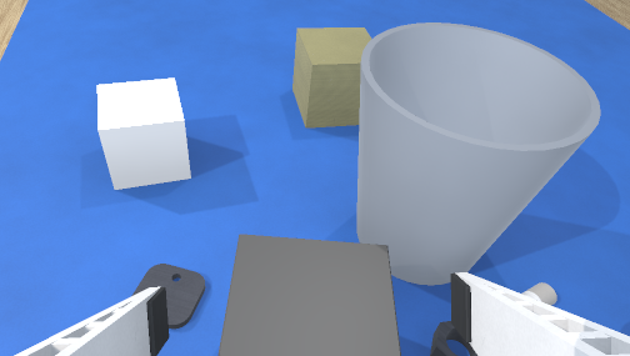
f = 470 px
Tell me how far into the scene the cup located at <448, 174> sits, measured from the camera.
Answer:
About 156 mm
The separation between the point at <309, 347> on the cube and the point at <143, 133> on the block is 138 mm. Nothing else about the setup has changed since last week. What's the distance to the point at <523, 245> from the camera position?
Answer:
About 238 mm
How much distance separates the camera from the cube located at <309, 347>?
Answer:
About 132 mm
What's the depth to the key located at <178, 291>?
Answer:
About 195 mm
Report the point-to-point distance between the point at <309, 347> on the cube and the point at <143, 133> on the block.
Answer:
138 mm
